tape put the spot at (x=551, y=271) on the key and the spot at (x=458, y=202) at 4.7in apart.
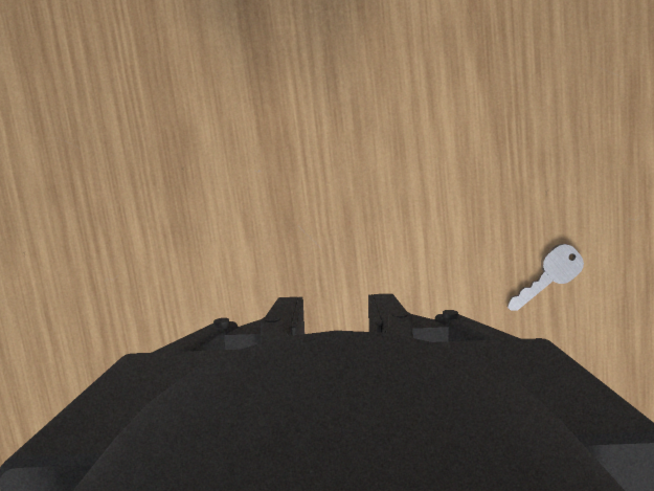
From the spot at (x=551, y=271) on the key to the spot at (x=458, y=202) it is 4.7in.
